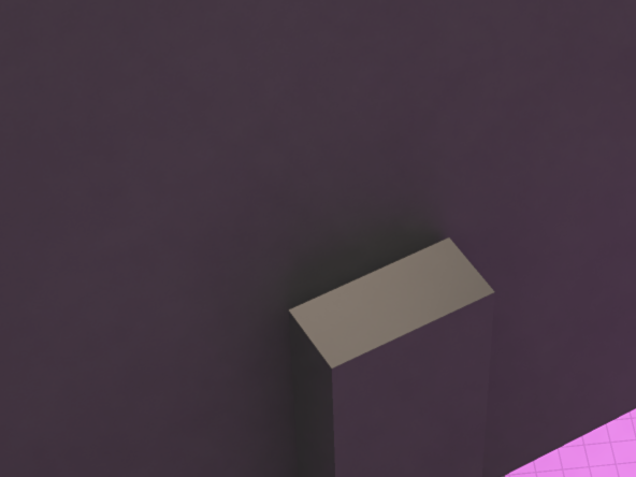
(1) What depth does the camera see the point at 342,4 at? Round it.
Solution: about 19 inches
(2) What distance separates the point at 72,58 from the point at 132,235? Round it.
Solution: about 3 inches
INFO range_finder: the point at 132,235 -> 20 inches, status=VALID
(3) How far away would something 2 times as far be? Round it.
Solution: 40 inches
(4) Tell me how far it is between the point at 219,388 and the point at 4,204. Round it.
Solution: about 5 inches
